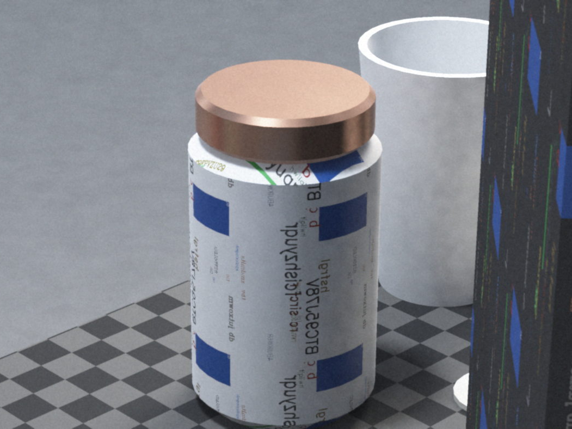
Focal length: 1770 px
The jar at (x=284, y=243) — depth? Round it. 55 cm or so.
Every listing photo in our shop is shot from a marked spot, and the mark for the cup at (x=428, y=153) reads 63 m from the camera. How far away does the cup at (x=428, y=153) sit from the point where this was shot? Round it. Roughly 63 cm. The 63 m figure must have the wrong number or unit.
